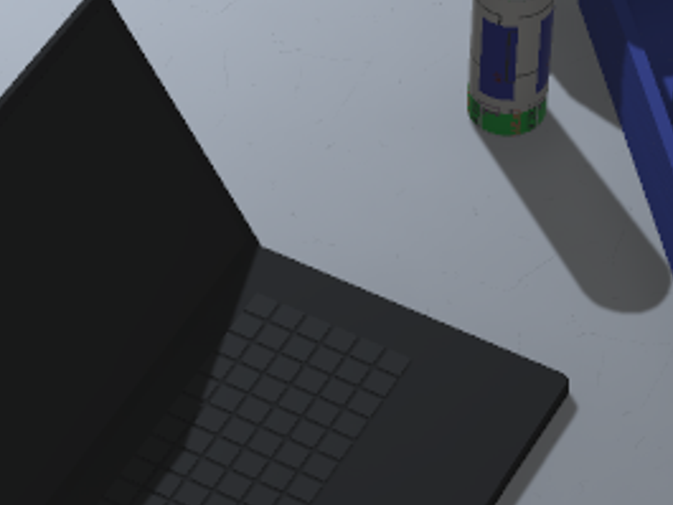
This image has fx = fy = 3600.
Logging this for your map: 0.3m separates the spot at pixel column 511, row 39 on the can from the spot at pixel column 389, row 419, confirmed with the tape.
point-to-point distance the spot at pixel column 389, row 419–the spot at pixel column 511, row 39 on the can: 0.3m
